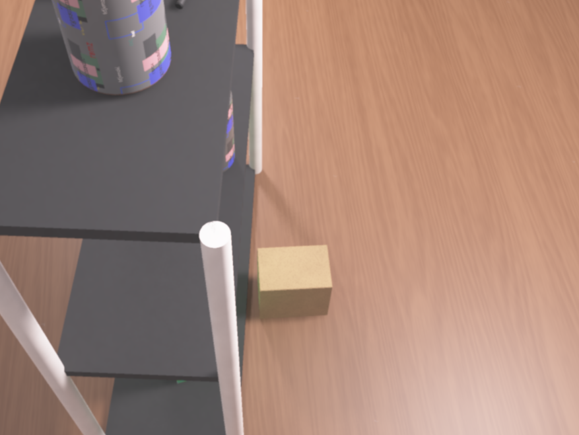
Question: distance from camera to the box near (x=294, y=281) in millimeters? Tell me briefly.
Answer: Depth: 930 millimetres.

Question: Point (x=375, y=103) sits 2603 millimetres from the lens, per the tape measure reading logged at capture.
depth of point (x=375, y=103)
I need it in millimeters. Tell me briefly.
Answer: Depth: 2603 millimetres.

